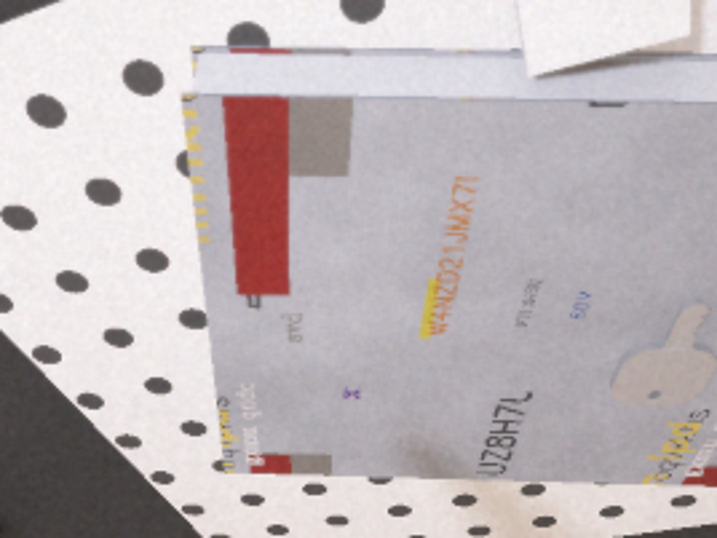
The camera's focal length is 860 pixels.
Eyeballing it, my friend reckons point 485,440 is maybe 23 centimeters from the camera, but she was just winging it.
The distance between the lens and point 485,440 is 29 centimeters.
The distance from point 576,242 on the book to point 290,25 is 9 centimeters.
